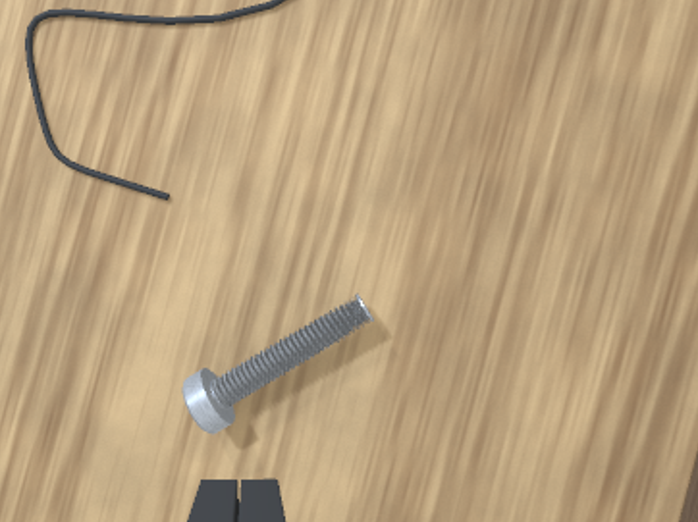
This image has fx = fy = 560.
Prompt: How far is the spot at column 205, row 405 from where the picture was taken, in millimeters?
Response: It's about 259 millimetres away.

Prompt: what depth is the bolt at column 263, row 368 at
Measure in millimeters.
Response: Close to 268 millimetres.

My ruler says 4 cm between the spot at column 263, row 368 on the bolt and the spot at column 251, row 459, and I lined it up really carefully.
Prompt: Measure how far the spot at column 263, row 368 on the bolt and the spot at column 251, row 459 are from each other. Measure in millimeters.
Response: 40 millimetres

